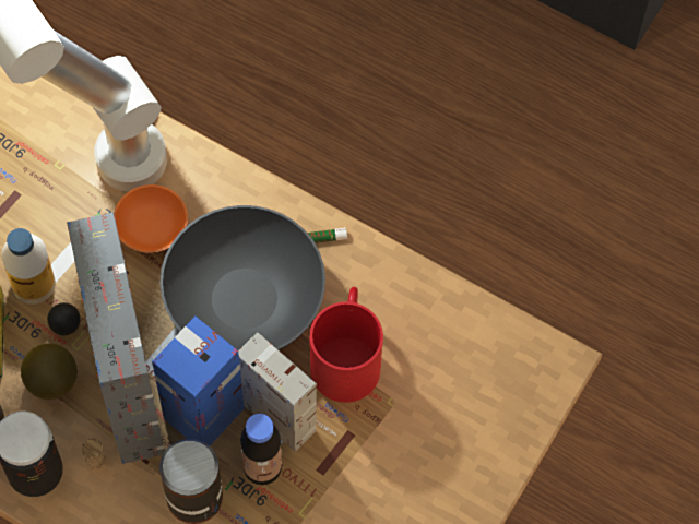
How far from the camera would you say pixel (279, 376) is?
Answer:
231 centimeters or so.
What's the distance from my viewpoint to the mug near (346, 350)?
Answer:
It's roughly 250 centimeters from the lens.
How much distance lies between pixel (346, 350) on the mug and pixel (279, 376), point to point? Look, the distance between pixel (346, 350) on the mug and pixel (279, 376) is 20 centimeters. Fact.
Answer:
I get 20 centimeters.
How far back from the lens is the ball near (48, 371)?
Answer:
242 centimeters from the camera.
